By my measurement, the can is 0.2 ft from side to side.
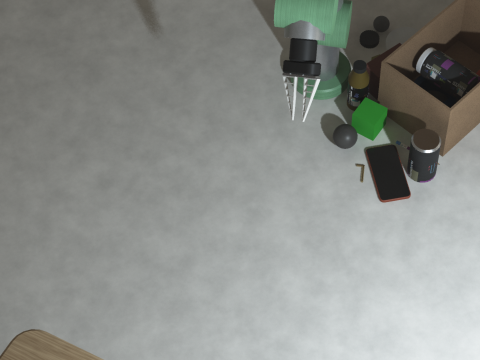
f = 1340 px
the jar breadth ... 0.2 ft
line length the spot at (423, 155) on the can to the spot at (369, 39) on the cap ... 1.4 ft
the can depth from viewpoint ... 9.1 ft
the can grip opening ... 0.2 ft
